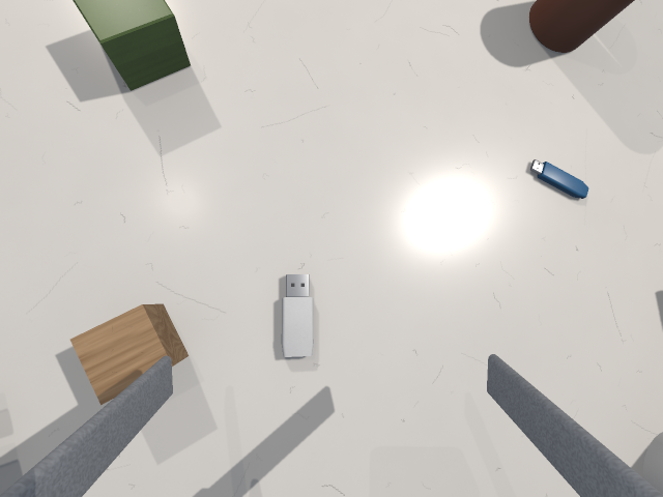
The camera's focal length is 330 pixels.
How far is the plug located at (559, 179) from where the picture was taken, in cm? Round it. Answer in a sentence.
I'd say 22 centimeters.
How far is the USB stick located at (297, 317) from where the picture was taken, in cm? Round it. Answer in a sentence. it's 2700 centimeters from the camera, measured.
2700 centimeters can't be right. It looks like about 17 centimeters.
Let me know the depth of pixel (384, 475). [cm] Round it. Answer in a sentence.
It's roughly 17 centimeters from the lens.
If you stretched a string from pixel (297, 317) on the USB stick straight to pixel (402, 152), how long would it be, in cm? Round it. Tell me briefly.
Roughly 12 centimeters in a straight line.
